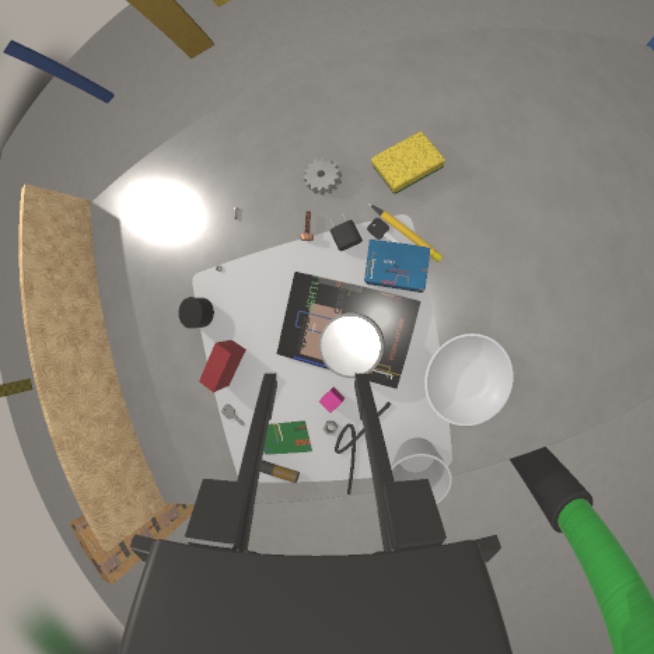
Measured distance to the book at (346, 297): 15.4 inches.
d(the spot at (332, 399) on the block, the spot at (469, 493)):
44.8 inches
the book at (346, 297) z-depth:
15.4 inches
